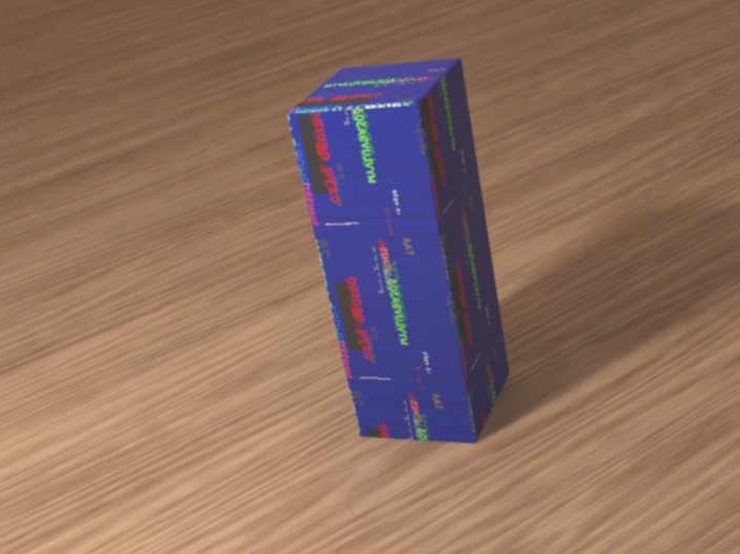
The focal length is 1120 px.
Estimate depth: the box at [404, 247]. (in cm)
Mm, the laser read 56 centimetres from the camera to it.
56 cm.

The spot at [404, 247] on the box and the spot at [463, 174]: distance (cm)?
5.5 cm.

